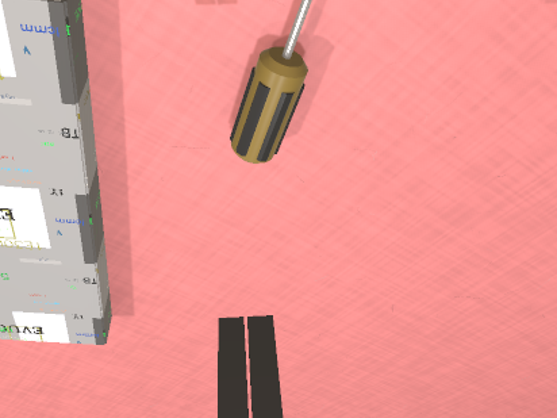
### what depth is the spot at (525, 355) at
Roughly 421 mm

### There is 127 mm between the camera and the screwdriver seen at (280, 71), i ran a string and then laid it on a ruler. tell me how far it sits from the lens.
127 mm

